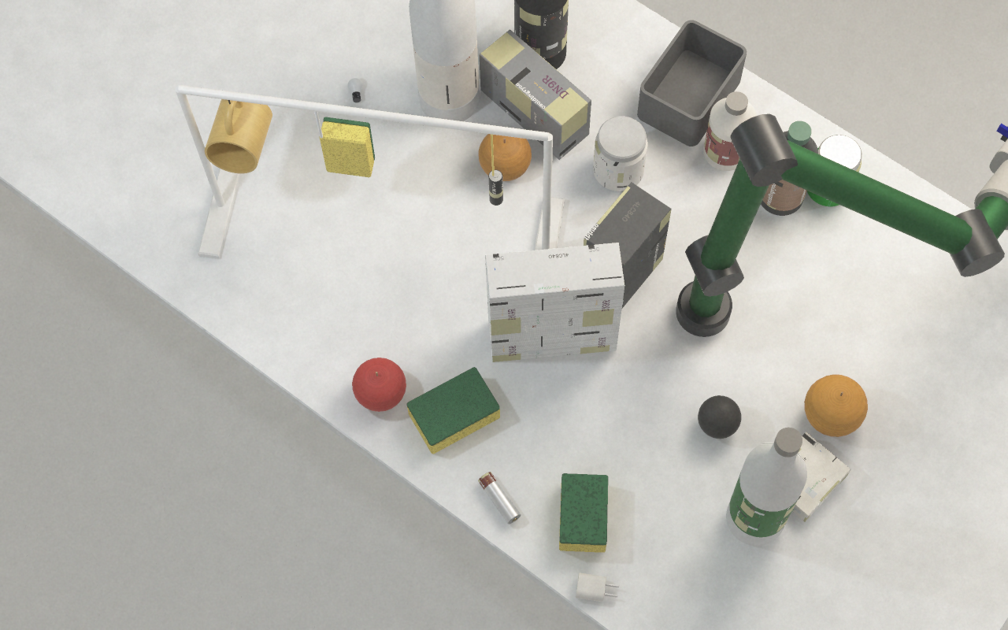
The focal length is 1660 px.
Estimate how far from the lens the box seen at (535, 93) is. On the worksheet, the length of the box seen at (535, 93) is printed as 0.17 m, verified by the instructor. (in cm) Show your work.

True span = 17.0 cm, as given
Edge pixels: (485, 50), (584, 138)
Span in pixels = √((584 − 485)² + (138 − 50)²) = 132 px
Distance = focal length × true span ÷ span in pixels = 1660 × 17.0 ÷ 132 = 213.8 cm
